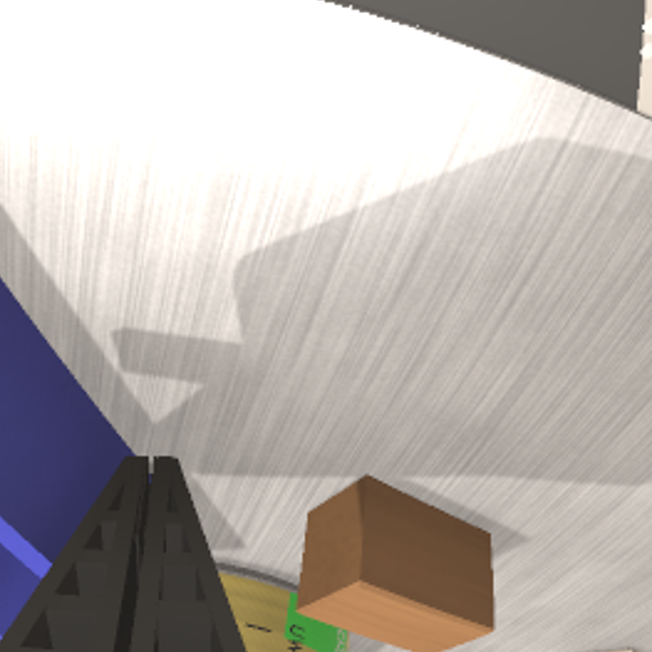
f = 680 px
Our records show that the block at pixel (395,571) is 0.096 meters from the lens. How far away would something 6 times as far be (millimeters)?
576 millimetres
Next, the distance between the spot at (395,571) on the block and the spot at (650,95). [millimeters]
71 millimetres
